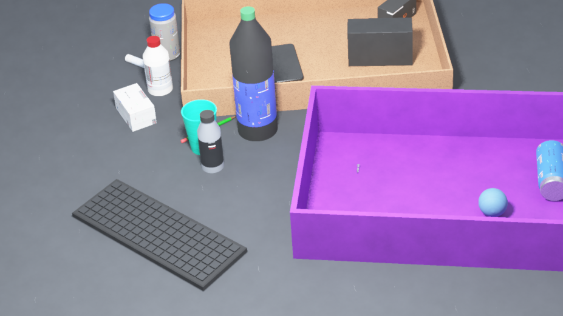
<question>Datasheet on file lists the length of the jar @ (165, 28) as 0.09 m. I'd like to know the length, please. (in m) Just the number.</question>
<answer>0.09</answer>
